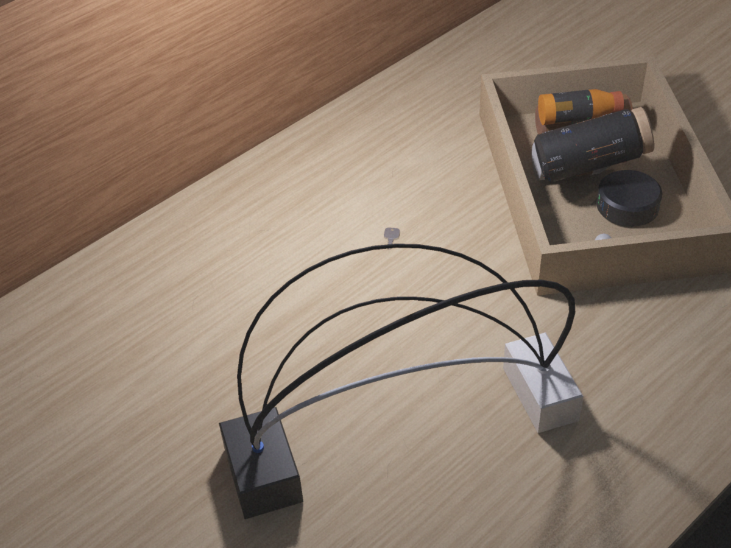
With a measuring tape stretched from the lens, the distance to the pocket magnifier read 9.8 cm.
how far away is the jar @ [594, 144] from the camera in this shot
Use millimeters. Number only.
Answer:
1437
